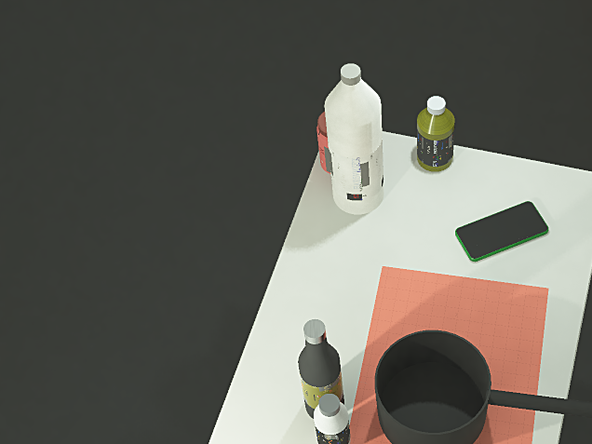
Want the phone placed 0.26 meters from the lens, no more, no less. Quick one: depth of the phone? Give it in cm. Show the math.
Actual size ≈ 14.4 cm
Edge pixels: (463, 246), (540, 215)
Size in the image = √((540 - 463)² + (246 - 215)²) = 83 px
Focal length ≈ 1180 px
Depth = focal length · actual size / size in the image = 1180 · 14.4 / 83 = 204.7 cm
